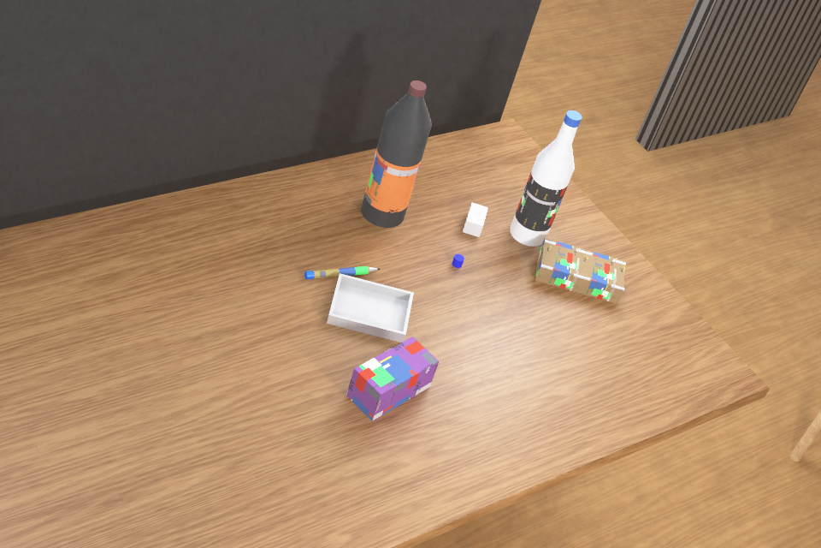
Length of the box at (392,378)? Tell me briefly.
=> Roughly 0.16 meters at its longest.
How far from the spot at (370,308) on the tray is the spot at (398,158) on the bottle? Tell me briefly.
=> About 0.29 meters.
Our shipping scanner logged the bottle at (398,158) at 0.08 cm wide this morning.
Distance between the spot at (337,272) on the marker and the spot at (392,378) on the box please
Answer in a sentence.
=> My estimate is 0.31 meters.
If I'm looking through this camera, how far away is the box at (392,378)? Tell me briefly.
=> About 2.07 meters.
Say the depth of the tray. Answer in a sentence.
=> That's 2.27 meters.
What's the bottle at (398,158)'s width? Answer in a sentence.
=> That 0.08 cm doesn't fit this picture. I'd estimate 0.08 meters.
